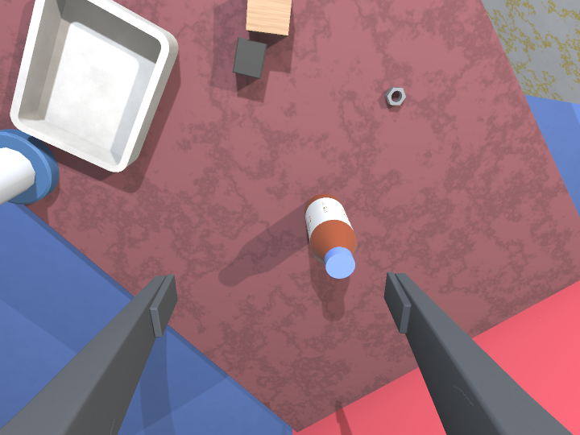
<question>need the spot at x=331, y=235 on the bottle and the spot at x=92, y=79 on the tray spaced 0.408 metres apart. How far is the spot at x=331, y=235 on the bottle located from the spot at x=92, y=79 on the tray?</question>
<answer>0.32 metres</answer>
